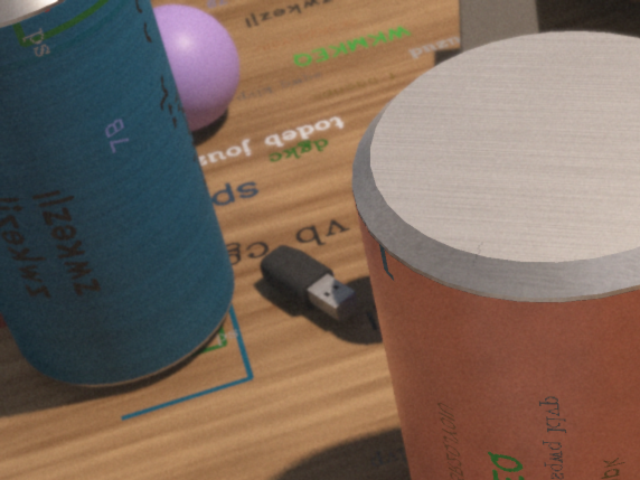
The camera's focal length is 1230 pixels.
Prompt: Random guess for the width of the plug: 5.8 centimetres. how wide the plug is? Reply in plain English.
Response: Probably around 1.3 centimetres.

